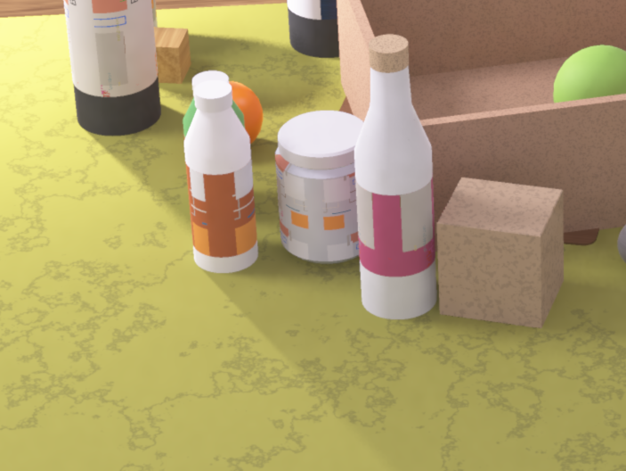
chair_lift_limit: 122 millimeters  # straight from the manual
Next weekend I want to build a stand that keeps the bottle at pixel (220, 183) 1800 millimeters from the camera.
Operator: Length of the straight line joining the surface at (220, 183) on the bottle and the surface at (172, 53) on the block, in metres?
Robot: About 0.33 m.
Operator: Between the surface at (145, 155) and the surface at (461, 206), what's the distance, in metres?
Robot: 0.38 m or so.
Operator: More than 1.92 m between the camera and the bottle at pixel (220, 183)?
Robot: Yep.
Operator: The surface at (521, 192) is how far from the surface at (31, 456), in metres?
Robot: I get 0.44 m.
